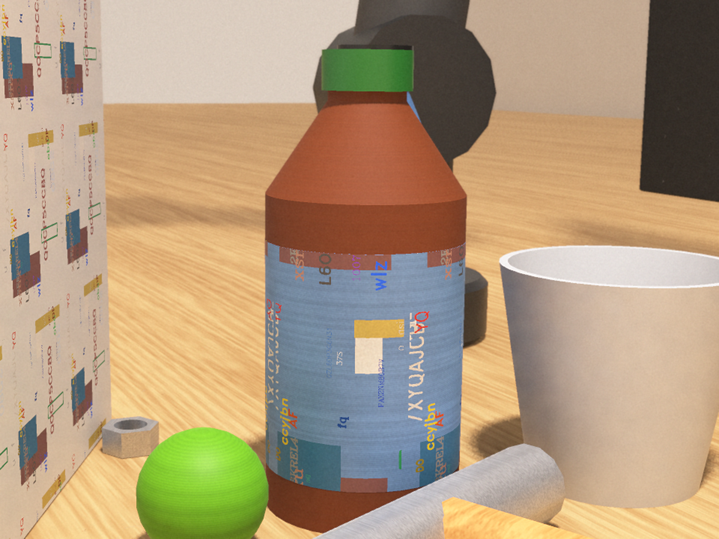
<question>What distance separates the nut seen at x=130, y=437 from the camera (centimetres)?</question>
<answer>approximately 42.8cm</answer>
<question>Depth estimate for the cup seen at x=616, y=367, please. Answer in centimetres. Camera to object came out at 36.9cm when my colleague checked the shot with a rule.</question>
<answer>36.9cm</answer>
